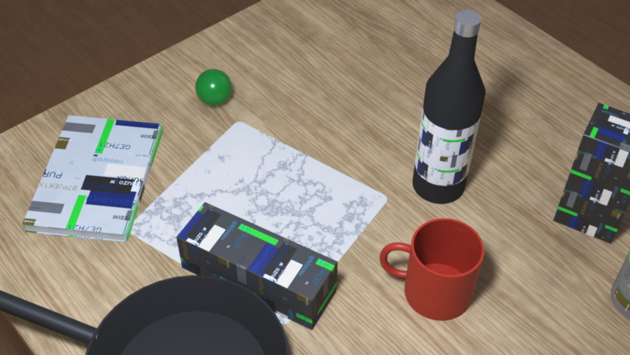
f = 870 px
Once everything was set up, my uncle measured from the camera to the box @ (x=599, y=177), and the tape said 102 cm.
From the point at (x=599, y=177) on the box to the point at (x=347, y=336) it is 35 cm.
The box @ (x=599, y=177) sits 102 cm from the camera.
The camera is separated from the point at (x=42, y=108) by 214 cm.
